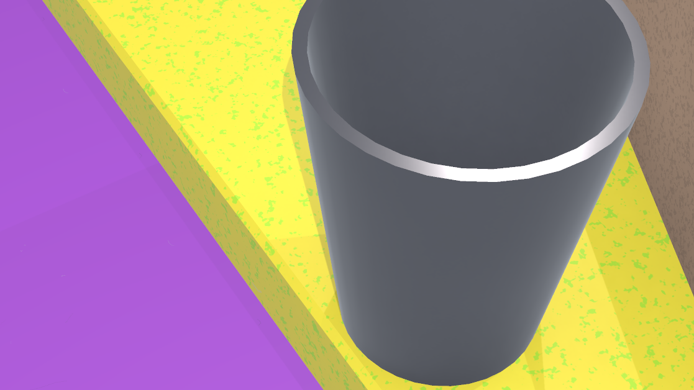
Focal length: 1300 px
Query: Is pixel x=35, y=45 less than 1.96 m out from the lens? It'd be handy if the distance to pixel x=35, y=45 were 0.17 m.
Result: yes
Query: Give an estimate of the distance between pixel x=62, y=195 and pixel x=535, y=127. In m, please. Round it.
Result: 0.89
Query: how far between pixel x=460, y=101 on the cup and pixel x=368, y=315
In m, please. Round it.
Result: 0.05
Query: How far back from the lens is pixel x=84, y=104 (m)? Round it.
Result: 1.21
